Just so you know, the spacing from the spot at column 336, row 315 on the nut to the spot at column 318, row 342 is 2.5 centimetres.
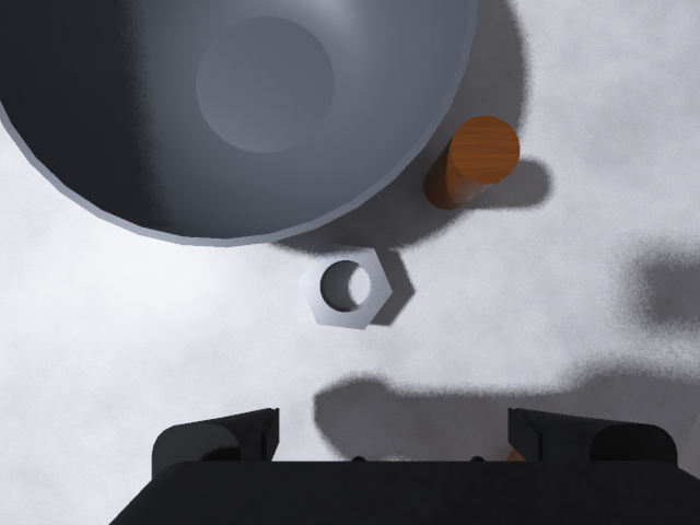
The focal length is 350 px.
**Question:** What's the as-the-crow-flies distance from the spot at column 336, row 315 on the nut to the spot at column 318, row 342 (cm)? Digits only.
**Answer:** 2.5

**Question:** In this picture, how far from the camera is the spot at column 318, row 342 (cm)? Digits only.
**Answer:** 16

